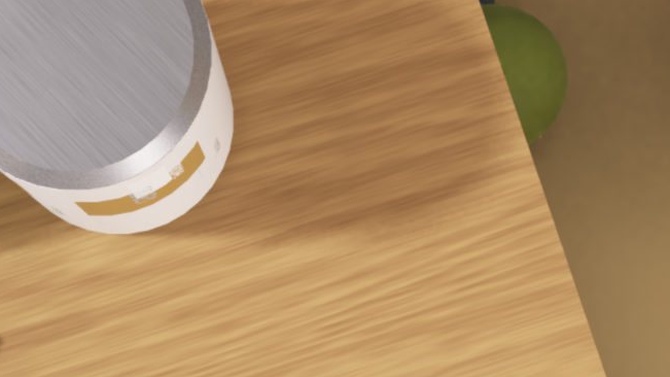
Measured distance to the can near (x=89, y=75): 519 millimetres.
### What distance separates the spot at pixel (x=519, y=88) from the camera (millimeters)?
1043

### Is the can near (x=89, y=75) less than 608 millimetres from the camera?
yep

